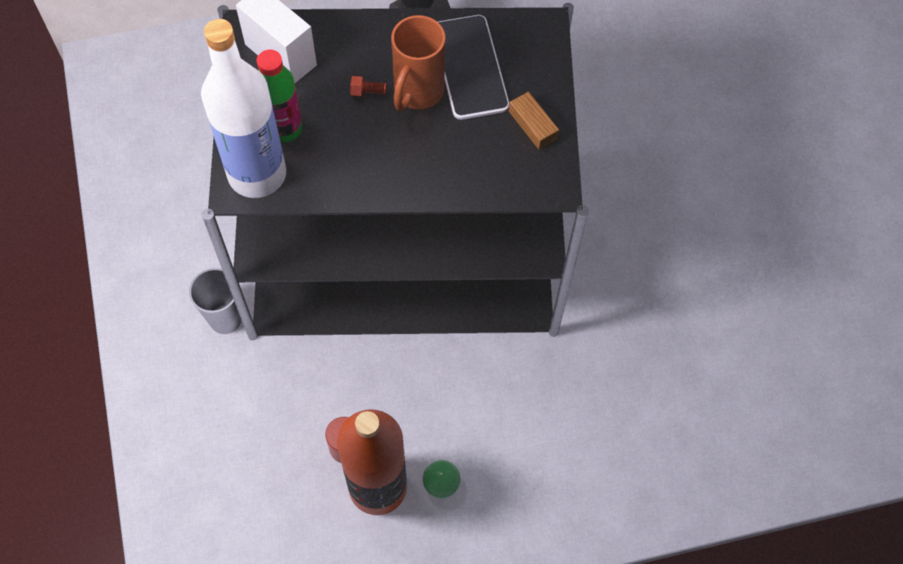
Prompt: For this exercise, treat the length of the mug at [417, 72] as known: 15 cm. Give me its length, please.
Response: 15 cm, as you mentioned.

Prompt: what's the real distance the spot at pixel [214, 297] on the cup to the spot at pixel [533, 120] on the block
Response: 76 cm

